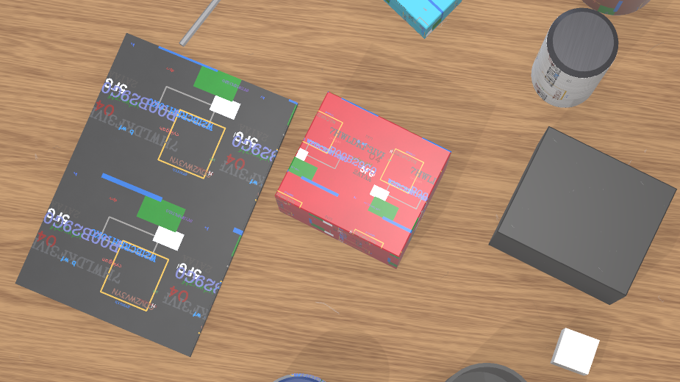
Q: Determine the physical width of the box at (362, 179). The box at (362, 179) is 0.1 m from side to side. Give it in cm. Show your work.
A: Physical size = 10.0 cm, as given
So the width is 10.0 cm.
